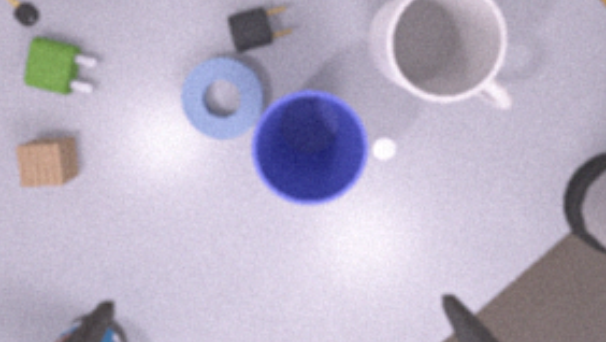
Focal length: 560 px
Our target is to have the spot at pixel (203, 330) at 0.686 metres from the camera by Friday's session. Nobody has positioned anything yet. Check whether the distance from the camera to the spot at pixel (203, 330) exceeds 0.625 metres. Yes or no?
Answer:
No
